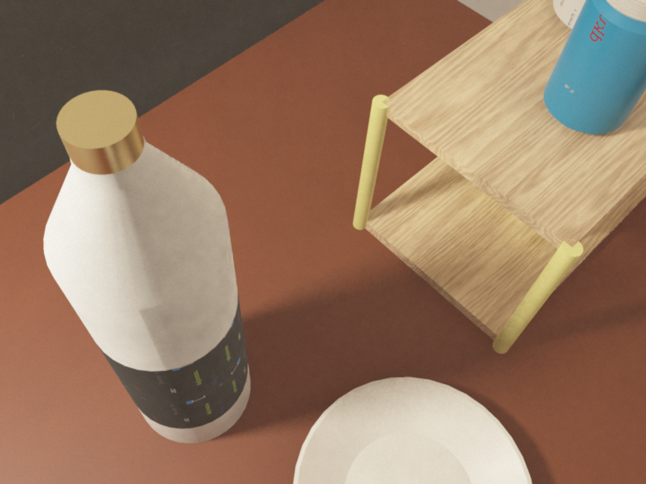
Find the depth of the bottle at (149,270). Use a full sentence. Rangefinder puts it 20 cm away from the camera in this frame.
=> The z-distance from the camera to the bottle at (149,270) is 20 cm.
